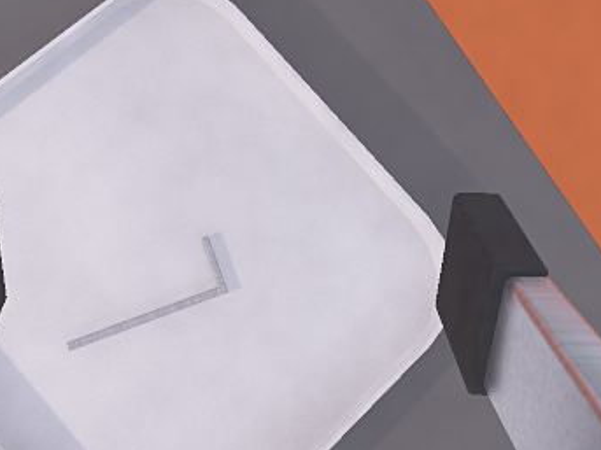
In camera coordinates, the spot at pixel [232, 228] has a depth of 313 mm.
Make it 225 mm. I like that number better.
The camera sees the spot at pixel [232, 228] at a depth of 313 mm.
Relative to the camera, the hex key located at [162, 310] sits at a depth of 299 mm.
